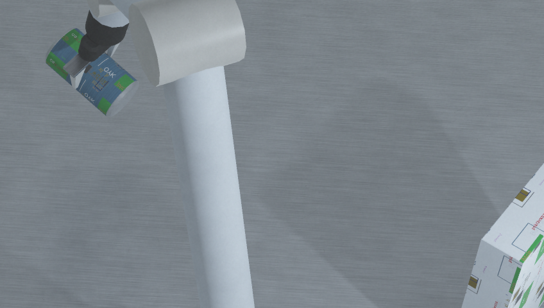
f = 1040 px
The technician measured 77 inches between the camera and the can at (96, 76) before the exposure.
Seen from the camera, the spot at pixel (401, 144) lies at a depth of 87 inches.
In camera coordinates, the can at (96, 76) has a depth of 77 inches.
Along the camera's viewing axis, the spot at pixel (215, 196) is 55.5 inches out.
